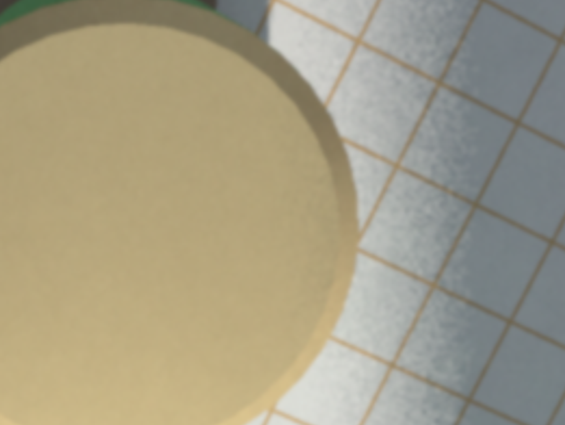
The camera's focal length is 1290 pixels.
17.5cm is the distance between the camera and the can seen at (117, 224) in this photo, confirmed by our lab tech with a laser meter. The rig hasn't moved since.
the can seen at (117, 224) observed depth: 17.5cm.
